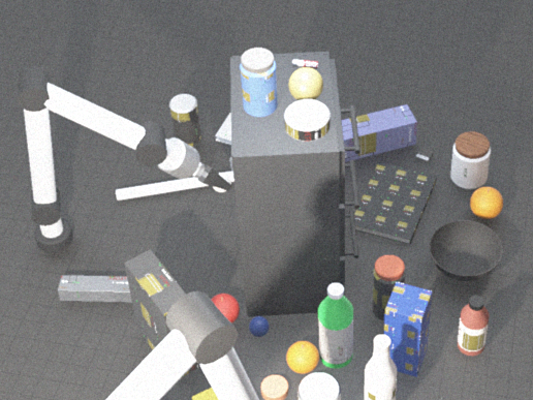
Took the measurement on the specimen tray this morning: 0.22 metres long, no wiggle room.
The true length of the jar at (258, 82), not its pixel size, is 0.13 metres.
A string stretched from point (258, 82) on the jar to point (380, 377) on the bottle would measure 0.6 metres.
